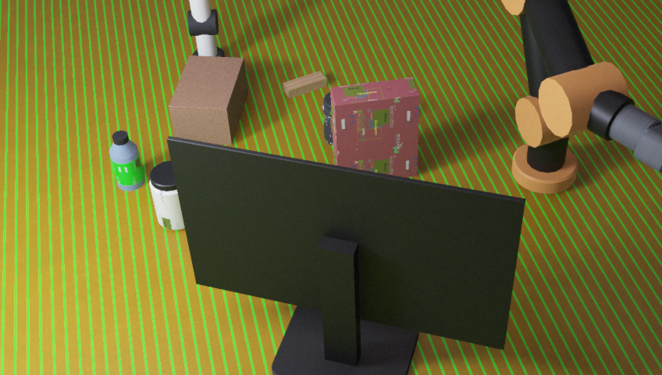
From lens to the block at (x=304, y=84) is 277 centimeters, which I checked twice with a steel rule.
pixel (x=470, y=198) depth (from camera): 167 centimeters
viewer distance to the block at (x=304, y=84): 277 centimeters
